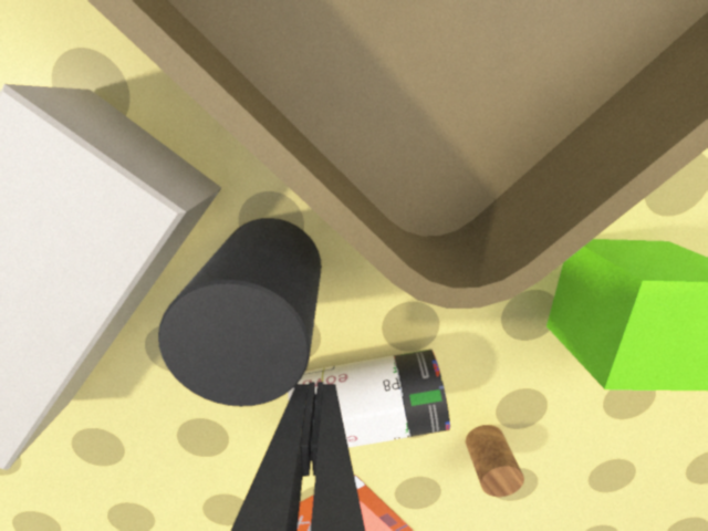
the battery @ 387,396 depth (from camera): 15 cm
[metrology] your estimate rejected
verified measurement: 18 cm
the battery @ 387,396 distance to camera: 18 cm
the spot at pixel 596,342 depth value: 17 cm
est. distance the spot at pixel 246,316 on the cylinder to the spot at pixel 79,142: 8 cm
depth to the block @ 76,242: 14 cm
